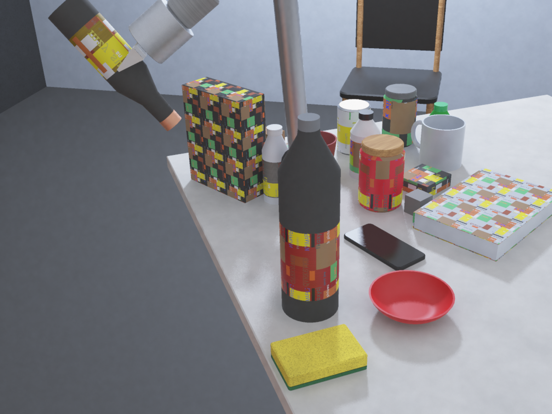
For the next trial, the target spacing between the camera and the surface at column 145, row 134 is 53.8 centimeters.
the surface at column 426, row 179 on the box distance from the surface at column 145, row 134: 280.8 centimeters.
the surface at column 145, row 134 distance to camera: 393.5 centimeters.
